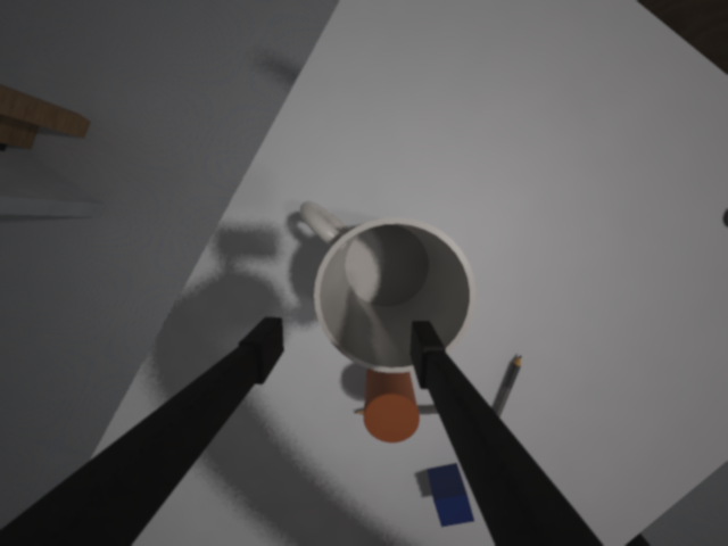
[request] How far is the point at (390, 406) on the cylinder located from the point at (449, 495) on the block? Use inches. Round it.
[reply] 5 inches
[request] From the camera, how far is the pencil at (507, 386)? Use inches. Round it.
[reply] 10 inches
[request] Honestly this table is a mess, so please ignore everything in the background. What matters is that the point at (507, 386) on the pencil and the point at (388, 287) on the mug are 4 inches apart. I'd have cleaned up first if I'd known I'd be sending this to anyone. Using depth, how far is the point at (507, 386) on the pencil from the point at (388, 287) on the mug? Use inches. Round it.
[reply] 4 inches
